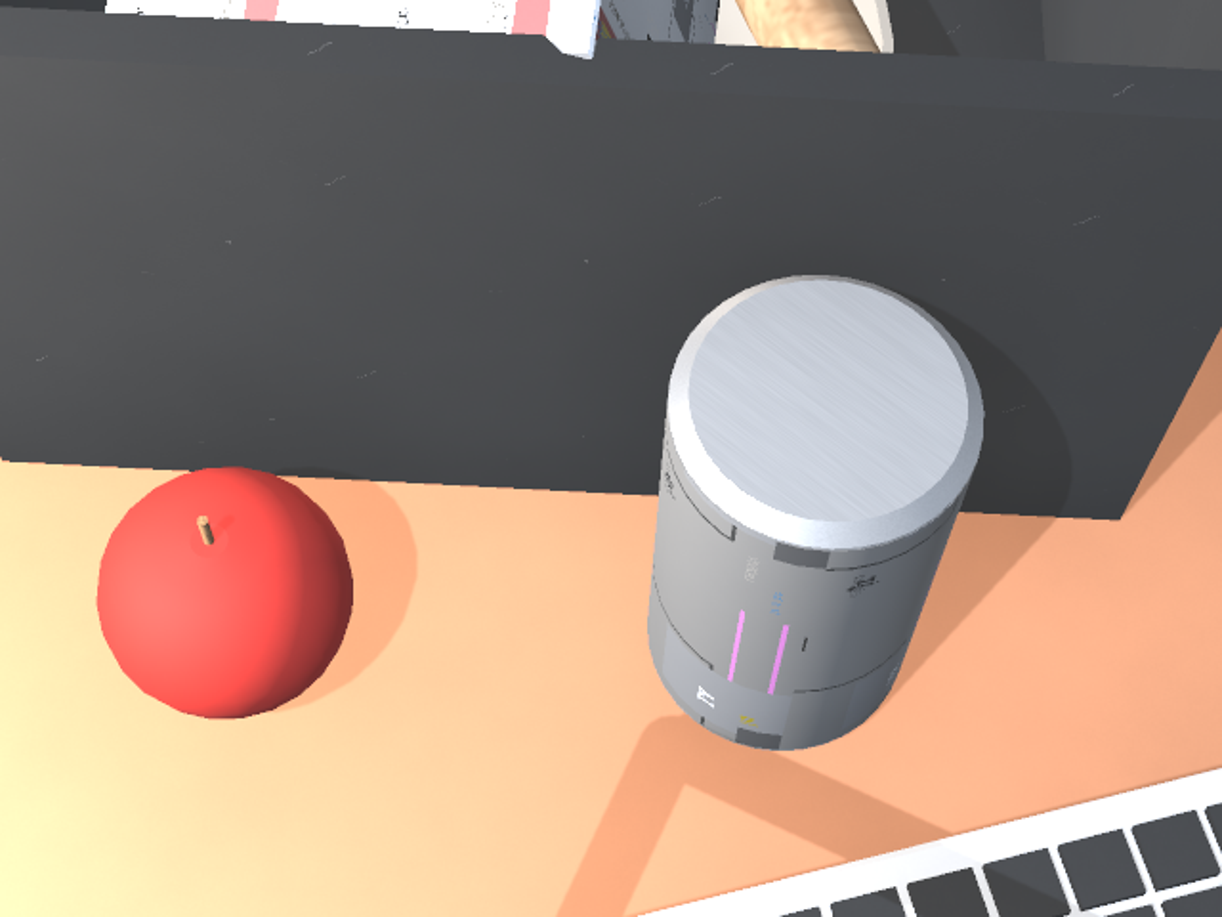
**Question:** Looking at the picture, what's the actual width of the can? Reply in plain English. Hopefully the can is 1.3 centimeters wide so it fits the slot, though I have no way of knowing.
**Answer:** That'd be about 6.3 centimeters.

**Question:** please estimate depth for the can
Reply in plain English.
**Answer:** The can sits about 41.3 centimeters away.

